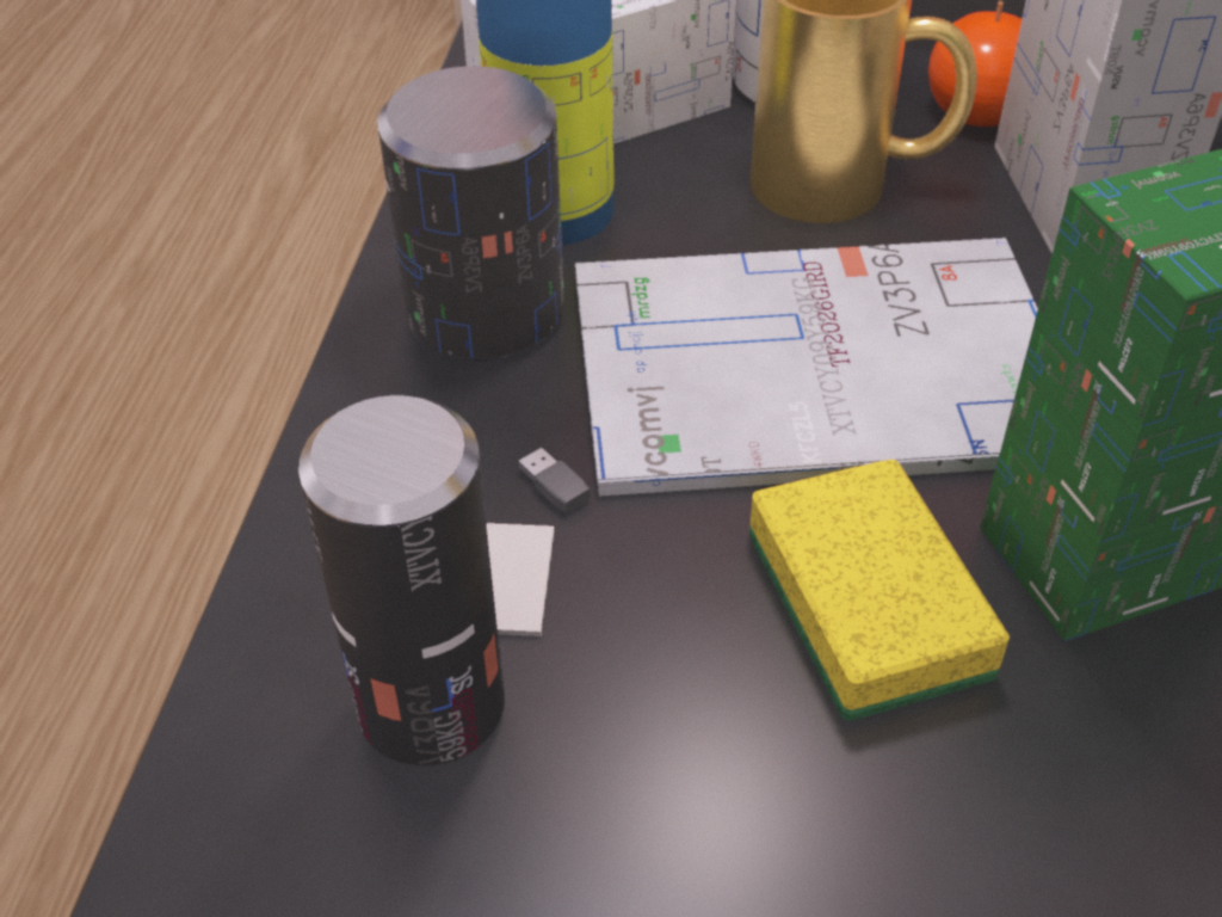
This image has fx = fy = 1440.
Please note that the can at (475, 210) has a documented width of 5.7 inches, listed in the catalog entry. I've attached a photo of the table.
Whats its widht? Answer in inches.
Measured across, the can at (475, 210) comes to 5.7 inches.
